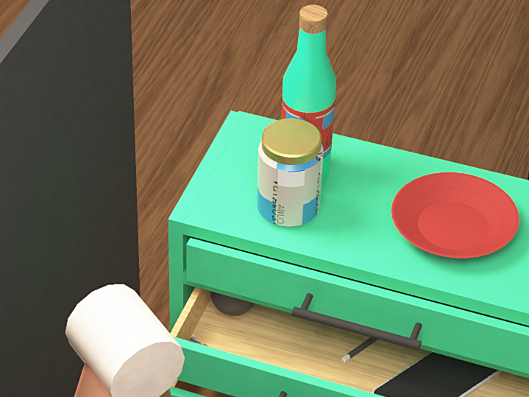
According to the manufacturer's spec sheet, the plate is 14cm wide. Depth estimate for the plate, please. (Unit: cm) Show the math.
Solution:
Physical size ≈ 14.0 cm (from the question)
Edges: (391, 215), (518, 215)
Size in pixels = 518 − 391 = 127 px
Focal length ≈ 1740 px
Depth = focal length × physical size / size in pixels = 1740 × 14.0 / 127 = 191.8 cm
